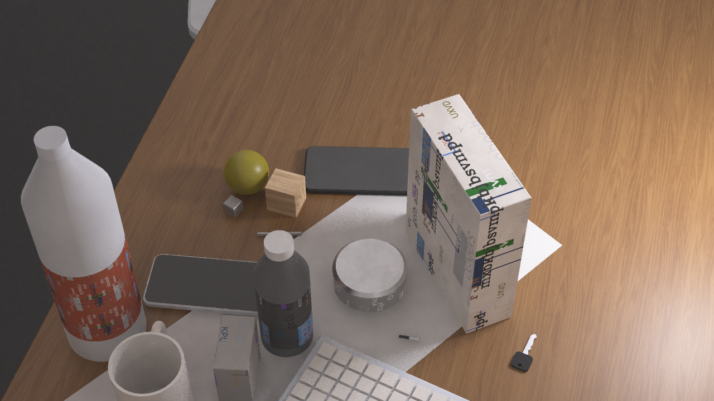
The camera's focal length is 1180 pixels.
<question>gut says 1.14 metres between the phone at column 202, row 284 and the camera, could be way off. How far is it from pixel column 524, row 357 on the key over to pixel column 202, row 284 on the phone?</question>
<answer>Roughly 0.37 metres in a straight line.</answer>
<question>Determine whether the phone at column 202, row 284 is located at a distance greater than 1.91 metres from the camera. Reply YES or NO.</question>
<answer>NO</answer>
